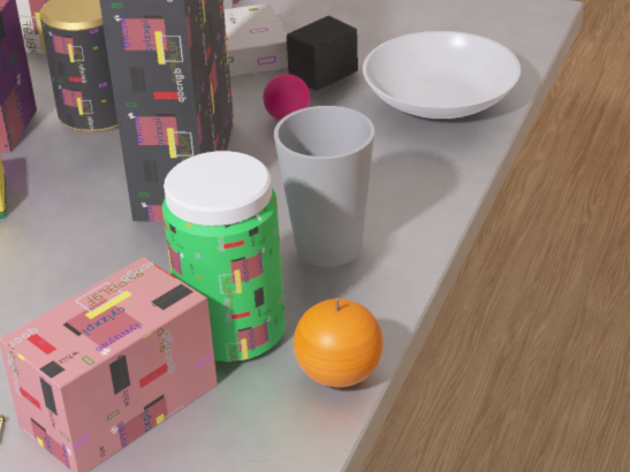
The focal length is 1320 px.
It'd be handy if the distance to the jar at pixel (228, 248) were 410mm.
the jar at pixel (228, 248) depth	873mm
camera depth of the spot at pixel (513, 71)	1207mm
